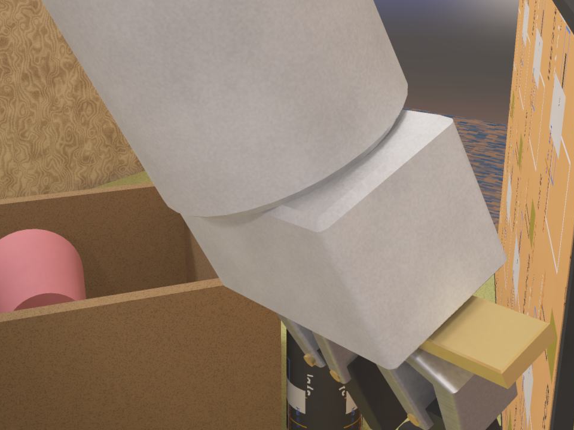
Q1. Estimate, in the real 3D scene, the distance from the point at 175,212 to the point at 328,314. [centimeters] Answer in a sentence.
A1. They're about 70.3 cm apart.

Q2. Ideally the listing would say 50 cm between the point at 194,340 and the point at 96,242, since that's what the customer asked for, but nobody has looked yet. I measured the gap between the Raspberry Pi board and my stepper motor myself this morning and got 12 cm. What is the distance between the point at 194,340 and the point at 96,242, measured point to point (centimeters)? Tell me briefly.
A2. 24.8 cm

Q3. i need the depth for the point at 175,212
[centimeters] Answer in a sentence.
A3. It's 91.4 cm away.

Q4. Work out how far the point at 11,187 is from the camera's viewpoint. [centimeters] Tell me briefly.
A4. Roughly 129.7 cm.

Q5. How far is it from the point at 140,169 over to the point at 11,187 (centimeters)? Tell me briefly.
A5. approx 25.4 cm

